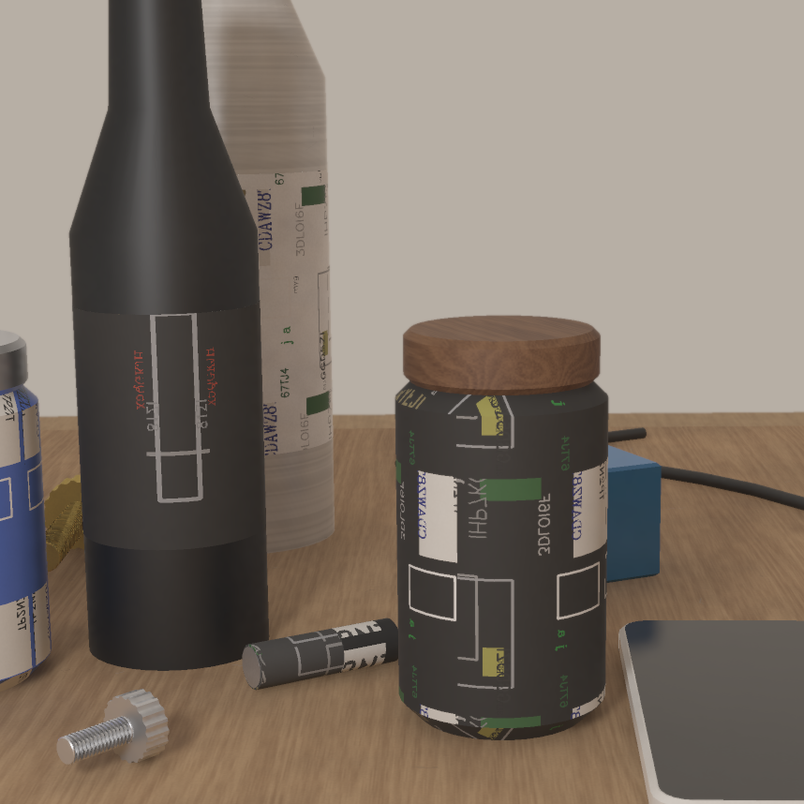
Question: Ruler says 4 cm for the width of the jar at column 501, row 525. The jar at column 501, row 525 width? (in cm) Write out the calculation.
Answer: True size ≈ 4.0 cm, as given
So the width is 4.0 cm.
